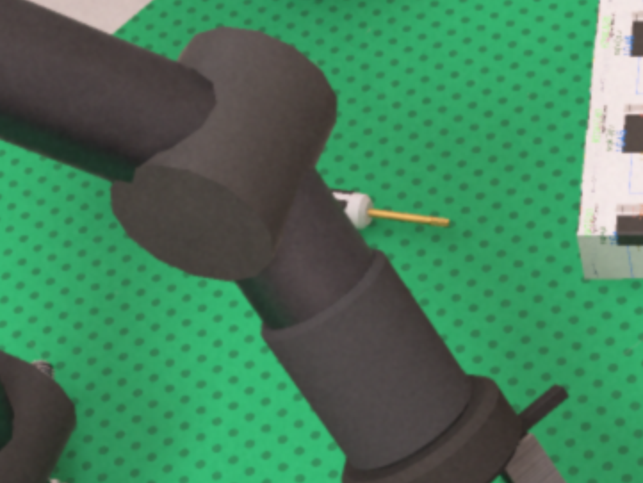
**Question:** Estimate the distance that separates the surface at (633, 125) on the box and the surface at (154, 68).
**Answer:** Close to 45.1 centimeters.

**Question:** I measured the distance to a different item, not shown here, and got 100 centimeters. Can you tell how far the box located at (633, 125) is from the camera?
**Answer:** The box located at (633, 125) sits about 136.7 centimeters away.

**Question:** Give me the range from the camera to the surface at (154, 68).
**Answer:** Looks like 98.3 centimeters.

